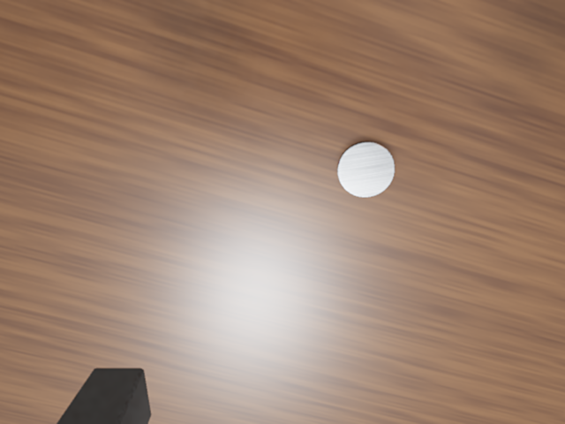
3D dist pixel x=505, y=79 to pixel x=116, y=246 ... 5in
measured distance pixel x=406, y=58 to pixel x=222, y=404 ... 6in
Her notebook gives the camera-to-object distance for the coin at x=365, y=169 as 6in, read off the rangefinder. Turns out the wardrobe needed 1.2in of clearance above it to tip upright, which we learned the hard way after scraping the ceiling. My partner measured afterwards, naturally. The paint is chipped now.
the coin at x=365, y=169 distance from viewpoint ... 6in
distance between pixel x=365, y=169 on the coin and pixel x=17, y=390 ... 6in
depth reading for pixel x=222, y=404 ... 7in
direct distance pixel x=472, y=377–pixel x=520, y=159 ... 3in
